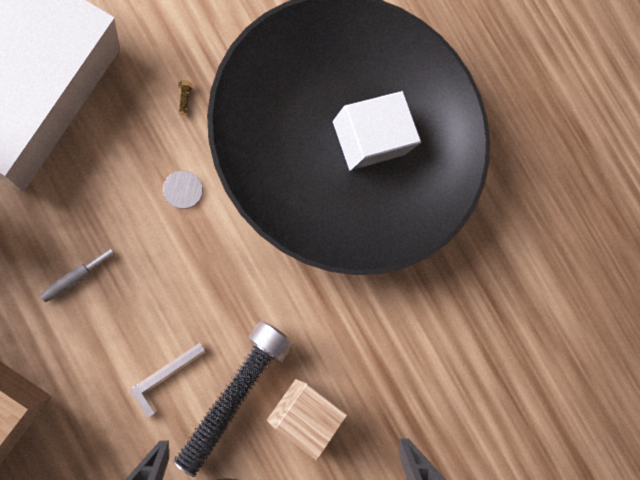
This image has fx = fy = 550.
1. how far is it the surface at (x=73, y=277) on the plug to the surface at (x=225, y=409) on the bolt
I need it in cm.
As the crow flies, the surface at (x=73, y=277) on the plug to the surface at (x=225, y=409) on the bolt is 11.4 centimeters.
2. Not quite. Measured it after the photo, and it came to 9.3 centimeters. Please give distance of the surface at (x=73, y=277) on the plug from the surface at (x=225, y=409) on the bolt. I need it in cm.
The segment joining the surface at (x=73, y=277) on the plug and the surface at (x=225, y=409) on the bolt has a length of 9.3 centimeters.
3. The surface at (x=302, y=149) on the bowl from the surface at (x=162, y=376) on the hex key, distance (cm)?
The distance from the surface at (x=302, y=149) on the bowl to the surface at (x=162, y=376) on the hex key is 13.4 centimeters.
